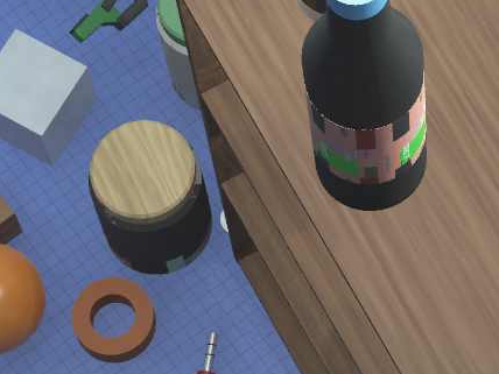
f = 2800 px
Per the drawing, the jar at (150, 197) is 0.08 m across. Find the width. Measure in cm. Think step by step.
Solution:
Actual size ≈ 8.0 cm (from the question)
There's nothing to calculate: the width is 8.0 cm.
